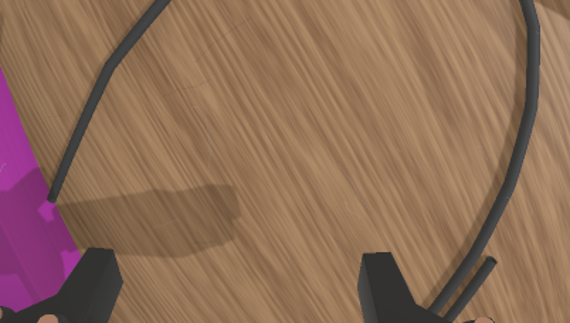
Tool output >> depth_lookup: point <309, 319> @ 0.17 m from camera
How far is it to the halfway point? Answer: 0.085 m
